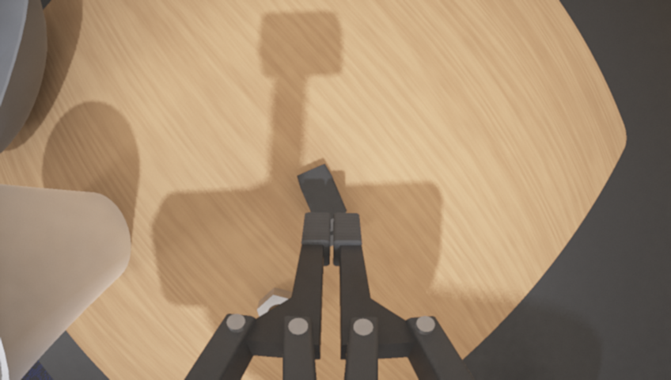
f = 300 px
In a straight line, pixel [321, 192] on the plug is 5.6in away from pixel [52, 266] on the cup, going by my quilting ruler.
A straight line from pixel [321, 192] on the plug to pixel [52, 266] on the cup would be 5.6in long.
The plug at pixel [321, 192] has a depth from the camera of 6.7in.
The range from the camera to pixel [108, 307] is 6.5in.
